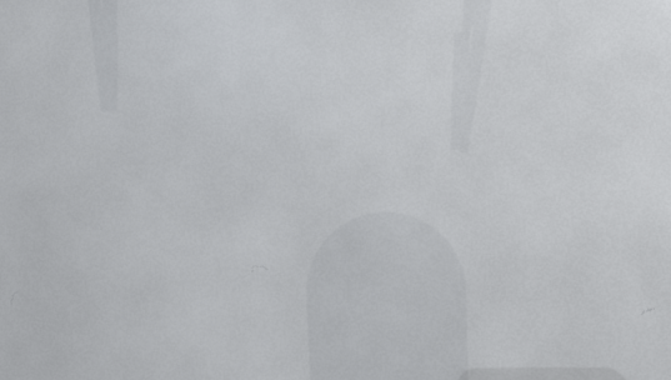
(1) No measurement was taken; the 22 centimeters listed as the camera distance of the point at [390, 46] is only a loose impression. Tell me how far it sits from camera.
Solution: Looks like 19.5 centimeters.
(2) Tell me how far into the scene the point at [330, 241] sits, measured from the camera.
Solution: Estimated at 19.6 centimeters.
